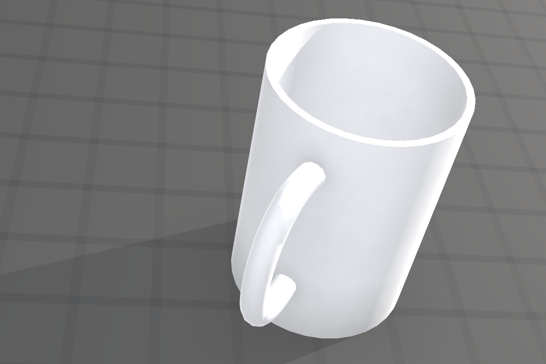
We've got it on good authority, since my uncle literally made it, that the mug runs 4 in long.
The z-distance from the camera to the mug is 8.5 in.
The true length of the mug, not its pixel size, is 4 in.
